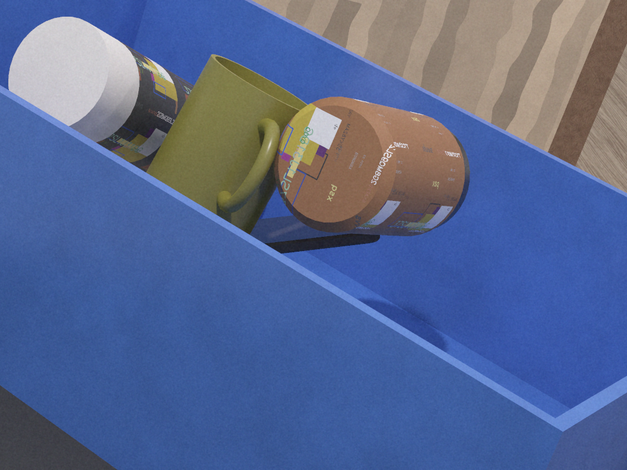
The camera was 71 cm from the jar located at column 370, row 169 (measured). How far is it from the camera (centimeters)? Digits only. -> 71
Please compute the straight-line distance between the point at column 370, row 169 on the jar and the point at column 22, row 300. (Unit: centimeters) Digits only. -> 16.5
